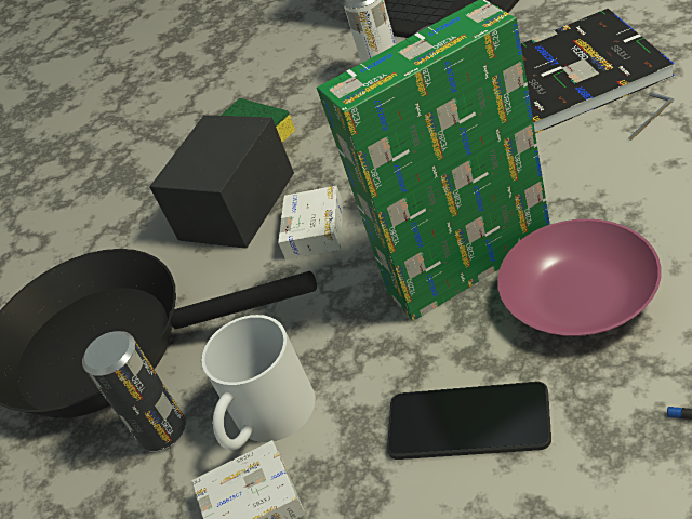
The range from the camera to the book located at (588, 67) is 118 centimeters.
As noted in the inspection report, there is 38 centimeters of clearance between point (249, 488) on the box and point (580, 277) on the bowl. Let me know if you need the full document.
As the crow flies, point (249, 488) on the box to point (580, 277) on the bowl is 38 centimeters.
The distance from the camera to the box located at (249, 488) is 82 centimeters.
